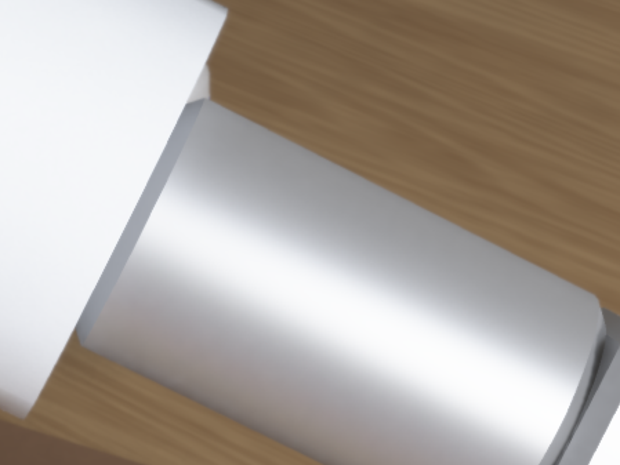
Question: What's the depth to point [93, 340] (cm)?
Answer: approx. 39.6 cm

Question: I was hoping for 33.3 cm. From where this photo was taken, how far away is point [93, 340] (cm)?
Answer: approx. 39.6 cm

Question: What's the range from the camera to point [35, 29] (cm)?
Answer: approx. 37.2 cm

